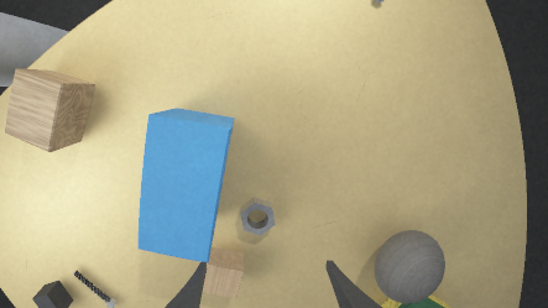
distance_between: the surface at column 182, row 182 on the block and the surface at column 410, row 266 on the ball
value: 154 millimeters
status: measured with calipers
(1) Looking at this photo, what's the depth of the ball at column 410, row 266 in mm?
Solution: 172 mm
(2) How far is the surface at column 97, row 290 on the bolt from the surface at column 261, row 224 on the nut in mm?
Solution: 155 mm
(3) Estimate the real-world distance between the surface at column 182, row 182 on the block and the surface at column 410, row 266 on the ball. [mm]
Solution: 154 mm
